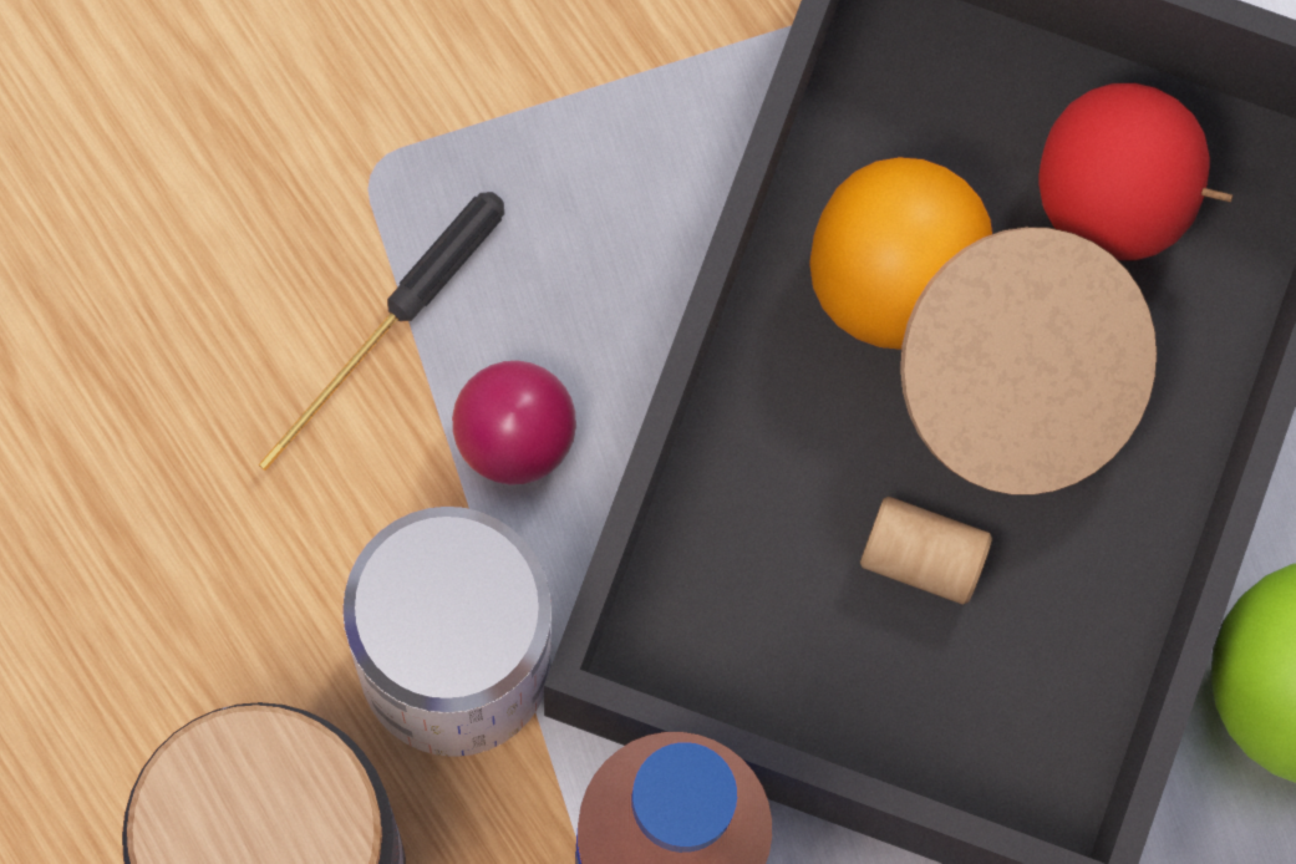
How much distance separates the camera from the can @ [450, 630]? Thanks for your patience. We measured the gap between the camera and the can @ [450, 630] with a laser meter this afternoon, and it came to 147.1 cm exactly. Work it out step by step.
Depth = 147.1 cm (from the question)
So the depth is 147.1 cm.
